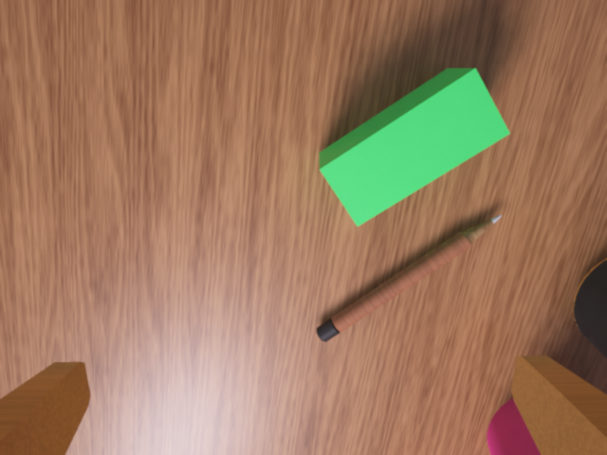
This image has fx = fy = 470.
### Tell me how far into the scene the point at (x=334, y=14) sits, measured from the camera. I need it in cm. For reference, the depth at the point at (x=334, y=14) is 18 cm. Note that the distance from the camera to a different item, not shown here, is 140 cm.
18cm

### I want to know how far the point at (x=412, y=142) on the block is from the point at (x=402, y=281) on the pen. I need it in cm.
6.9cm

